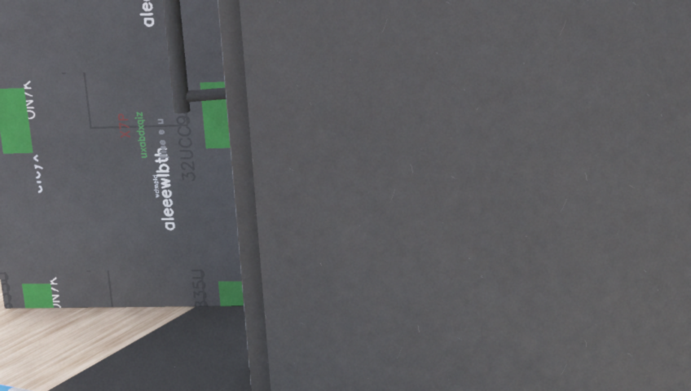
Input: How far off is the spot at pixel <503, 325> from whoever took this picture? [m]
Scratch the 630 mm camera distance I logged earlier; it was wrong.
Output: Approx. 0.71 metres
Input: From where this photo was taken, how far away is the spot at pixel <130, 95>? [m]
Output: Approx. 1.002 metres
